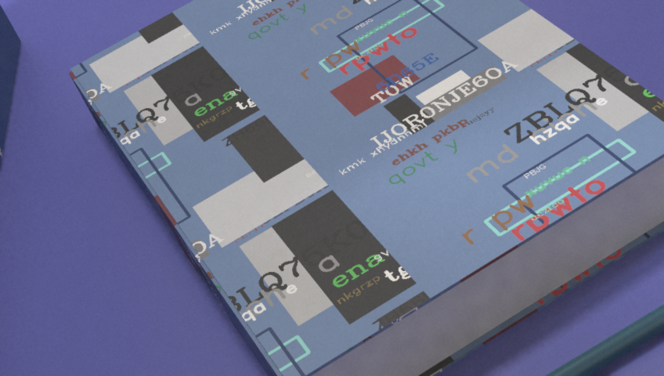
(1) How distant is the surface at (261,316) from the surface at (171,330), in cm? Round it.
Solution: ~5 cm
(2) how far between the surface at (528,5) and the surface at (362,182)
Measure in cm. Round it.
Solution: ~11 cm
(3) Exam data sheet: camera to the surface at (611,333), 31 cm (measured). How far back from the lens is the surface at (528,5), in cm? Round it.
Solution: ~41 cm
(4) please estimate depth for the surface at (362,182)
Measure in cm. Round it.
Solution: ~34 cm
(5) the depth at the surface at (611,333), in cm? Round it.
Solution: 31 cm
